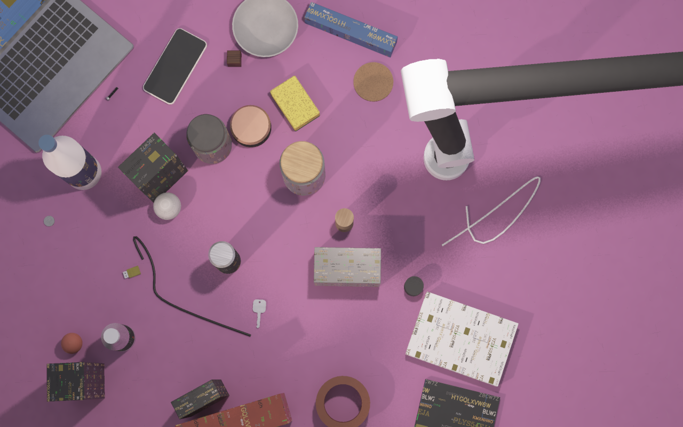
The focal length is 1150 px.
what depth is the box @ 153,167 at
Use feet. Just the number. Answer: 7.3
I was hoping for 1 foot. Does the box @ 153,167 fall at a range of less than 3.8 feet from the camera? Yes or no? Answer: No.
